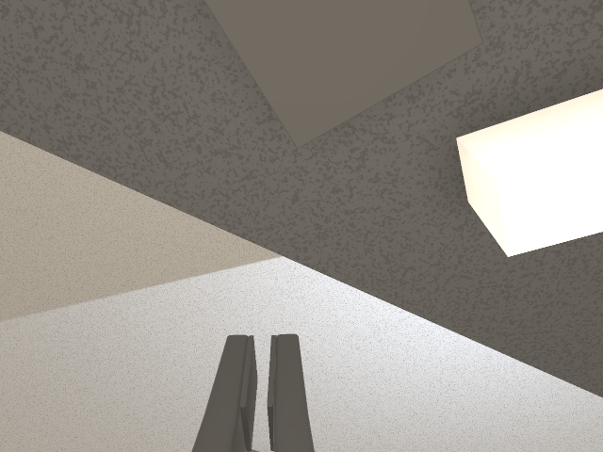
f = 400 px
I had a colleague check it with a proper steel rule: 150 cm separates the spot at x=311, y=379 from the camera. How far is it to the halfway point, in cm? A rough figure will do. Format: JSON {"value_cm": 75}
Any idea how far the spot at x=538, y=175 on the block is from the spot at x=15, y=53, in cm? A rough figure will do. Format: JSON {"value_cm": 34}
